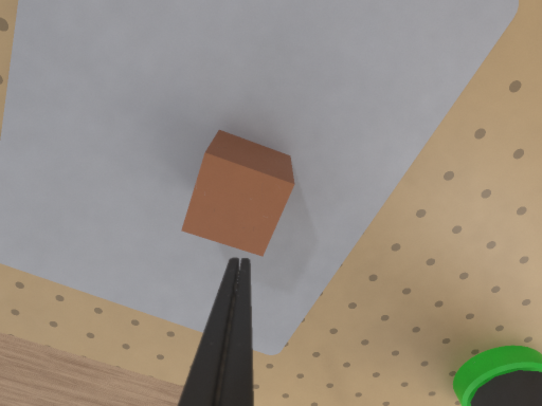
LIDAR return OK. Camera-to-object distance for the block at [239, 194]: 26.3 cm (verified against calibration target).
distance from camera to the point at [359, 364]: 45.2 cm
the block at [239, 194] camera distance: 26.3 cm
